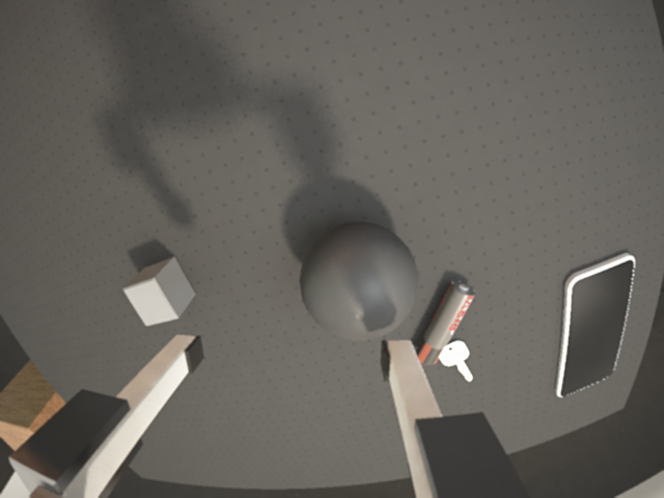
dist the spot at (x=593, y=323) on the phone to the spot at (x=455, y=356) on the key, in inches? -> 5 inches
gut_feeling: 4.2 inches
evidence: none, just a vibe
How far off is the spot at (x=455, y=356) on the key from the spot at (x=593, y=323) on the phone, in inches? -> 5 inches
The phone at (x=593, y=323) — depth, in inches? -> 8.8 inches
